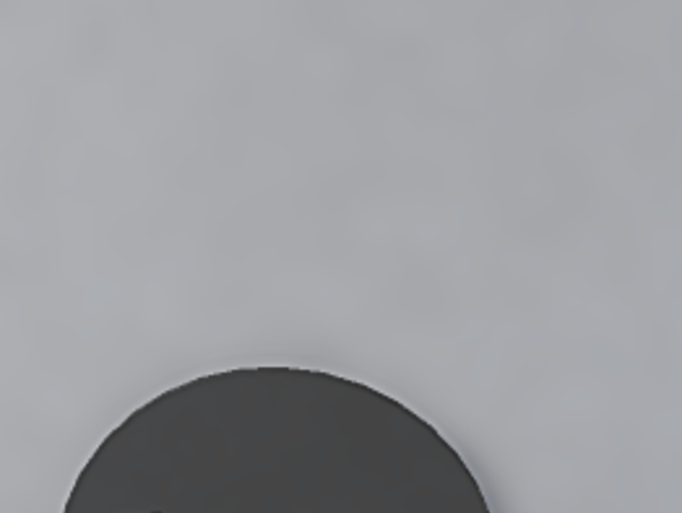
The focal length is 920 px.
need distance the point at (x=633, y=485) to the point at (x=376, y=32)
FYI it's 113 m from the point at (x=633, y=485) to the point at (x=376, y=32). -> 113 m can't be right. It looks like about 113 mm.
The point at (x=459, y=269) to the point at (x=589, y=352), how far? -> 34 mm
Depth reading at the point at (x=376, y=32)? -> 188 mm
